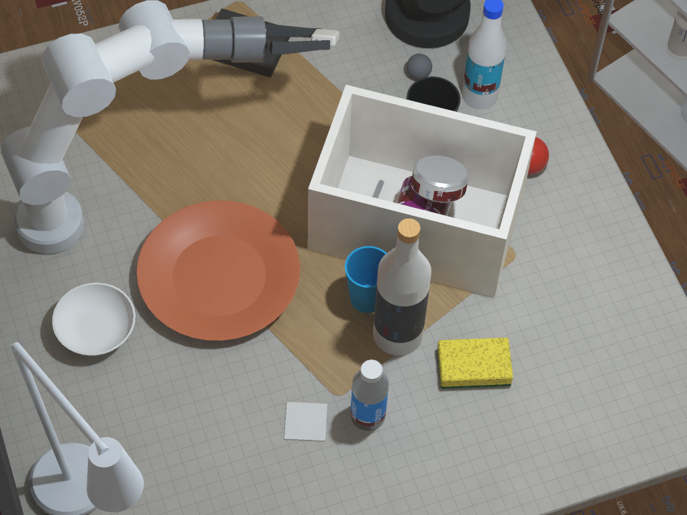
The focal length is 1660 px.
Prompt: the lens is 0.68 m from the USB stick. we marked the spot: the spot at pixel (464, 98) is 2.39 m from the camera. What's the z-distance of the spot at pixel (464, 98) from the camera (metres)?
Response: 2.39 m

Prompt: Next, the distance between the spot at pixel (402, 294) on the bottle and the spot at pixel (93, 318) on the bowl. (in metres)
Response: 0.43 m

